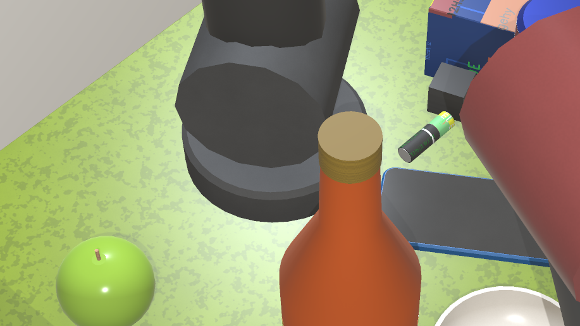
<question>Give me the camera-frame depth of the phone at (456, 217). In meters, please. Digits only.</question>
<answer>0.924</answer>
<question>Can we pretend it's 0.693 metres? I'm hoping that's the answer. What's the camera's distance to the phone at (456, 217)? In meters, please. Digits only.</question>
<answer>0.924</answer>
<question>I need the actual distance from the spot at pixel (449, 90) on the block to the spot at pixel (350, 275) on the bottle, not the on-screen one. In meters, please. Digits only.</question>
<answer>0.361</answer>
